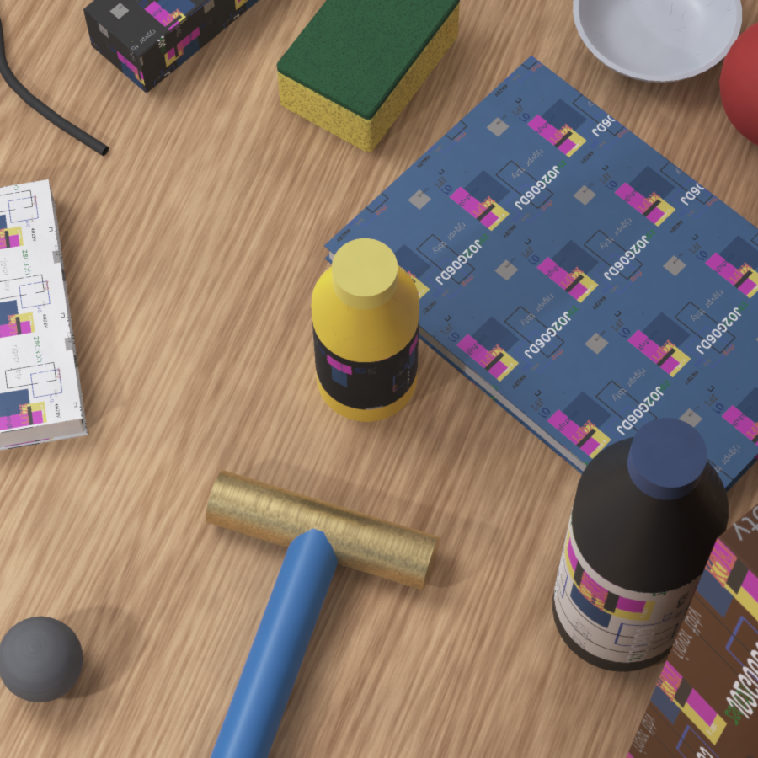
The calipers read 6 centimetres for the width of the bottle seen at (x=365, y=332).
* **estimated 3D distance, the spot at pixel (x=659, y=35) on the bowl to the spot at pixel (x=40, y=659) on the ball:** 58 centimetres
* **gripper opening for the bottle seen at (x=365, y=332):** 6 centimetres
